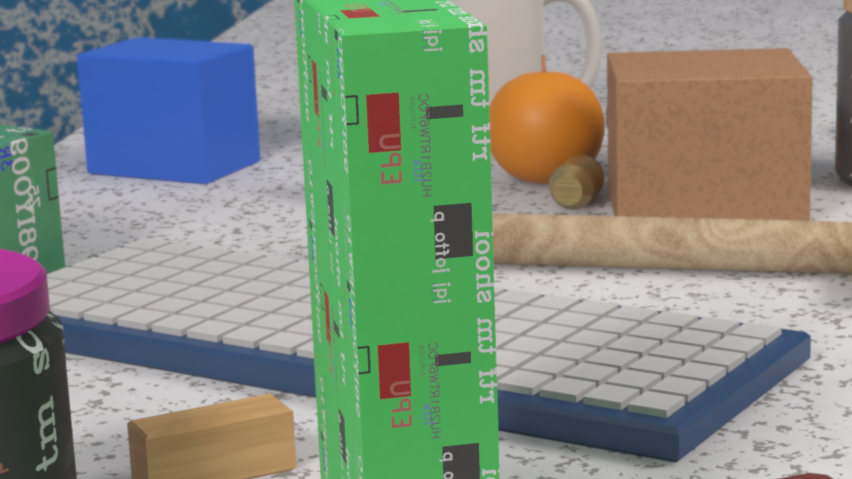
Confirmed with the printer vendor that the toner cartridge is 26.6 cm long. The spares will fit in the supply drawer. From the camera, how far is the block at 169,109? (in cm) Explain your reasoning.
True span ≈ 10.3 cm
Endpoints: (82, 116), (257, 105)
Span in the image = √((257 − 82)² + (116 − 105)²) = 175 px
Focal length ≈ 2040 px
Distance from the camera = focal length × true span / span in the image = 2040 × 10.3 / 175 = 120.1 cm
